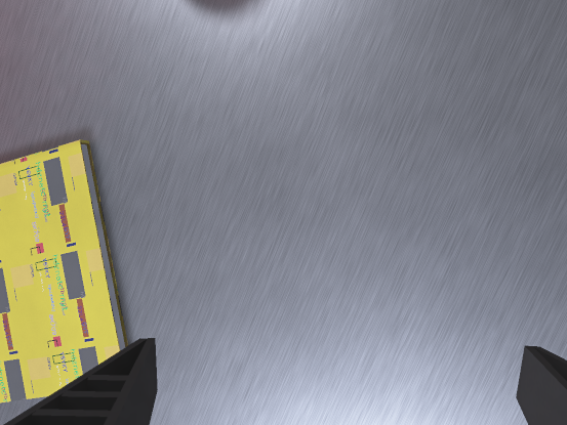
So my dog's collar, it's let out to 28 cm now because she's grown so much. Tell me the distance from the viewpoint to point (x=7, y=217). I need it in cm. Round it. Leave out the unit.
46
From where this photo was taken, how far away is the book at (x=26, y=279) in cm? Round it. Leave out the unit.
46
